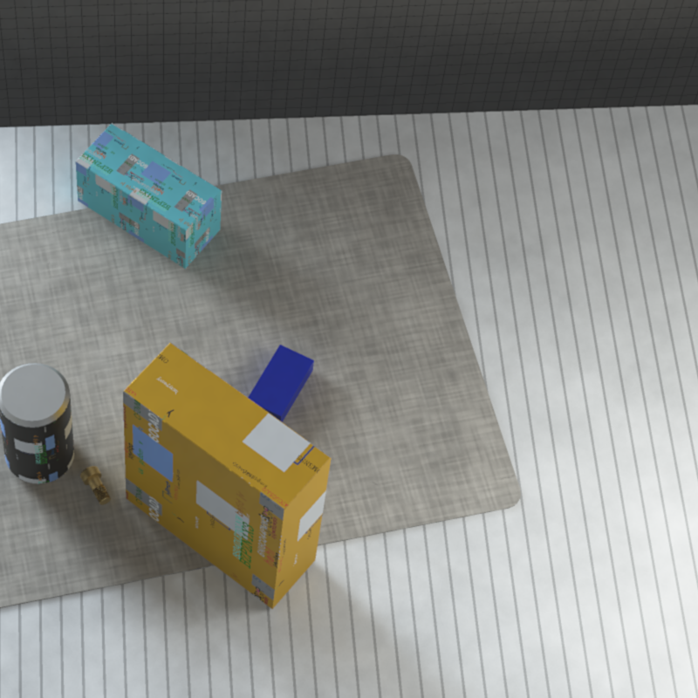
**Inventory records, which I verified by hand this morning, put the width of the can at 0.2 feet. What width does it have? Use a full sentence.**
Measured across, the can comes to 0.2 feet.

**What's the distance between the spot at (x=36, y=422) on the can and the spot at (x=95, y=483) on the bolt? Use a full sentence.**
A straight line from the spot at (x=36, y=422) on the can to the spot at (x=95, y=483) on the bolt would be 0.4 feet long.

